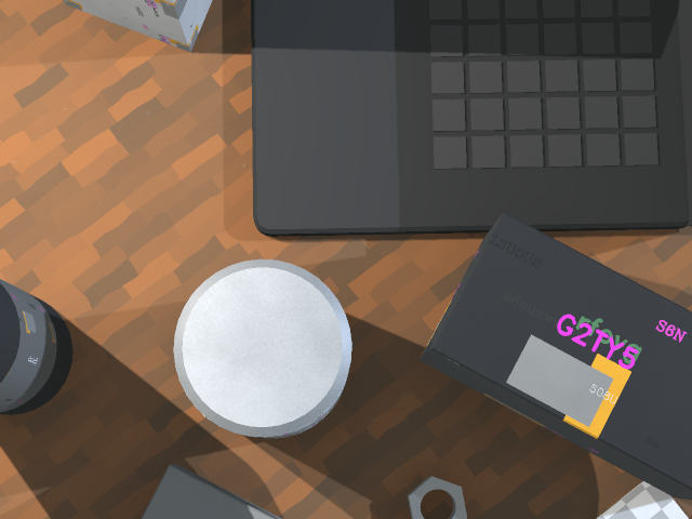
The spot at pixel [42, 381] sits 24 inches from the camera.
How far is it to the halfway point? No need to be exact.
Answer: It works out to 12 inches.
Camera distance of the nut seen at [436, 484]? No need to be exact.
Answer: Depth: 25 inches.
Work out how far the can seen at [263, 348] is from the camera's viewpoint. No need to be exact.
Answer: Depth: 22 inches.
